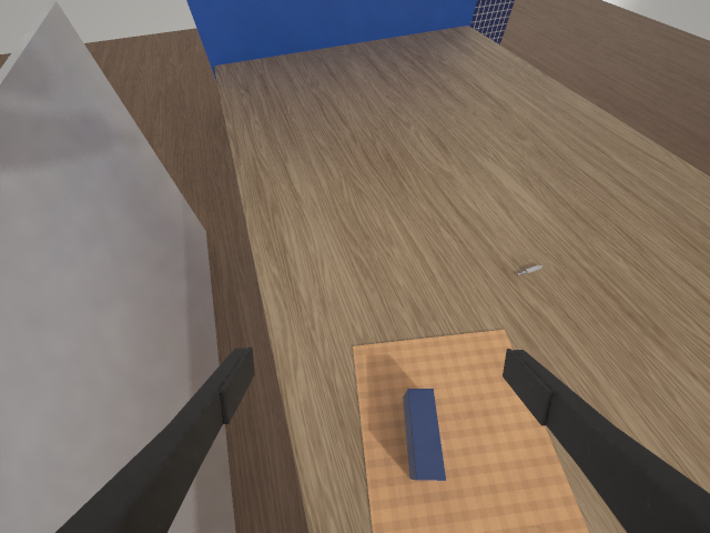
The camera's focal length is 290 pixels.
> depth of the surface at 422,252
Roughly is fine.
57 cm
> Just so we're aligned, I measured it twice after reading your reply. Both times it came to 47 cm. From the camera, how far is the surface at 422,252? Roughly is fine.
47 cm
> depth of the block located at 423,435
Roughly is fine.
29 cm
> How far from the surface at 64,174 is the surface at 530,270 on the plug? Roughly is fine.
81 cm
